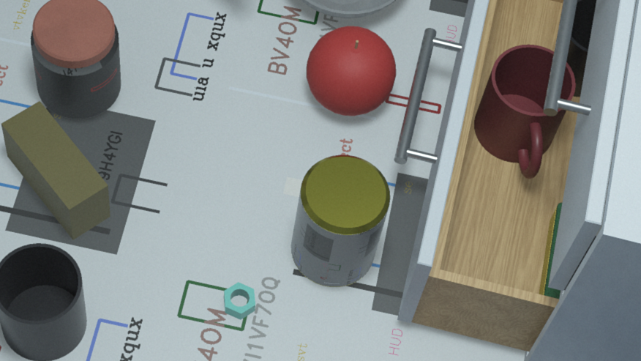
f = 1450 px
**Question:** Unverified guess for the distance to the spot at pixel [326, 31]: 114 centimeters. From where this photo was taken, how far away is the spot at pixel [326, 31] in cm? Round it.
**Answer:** 139 centimeters.

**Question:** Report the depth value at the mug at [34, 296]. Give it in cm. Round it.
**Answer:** 122 centimeters.

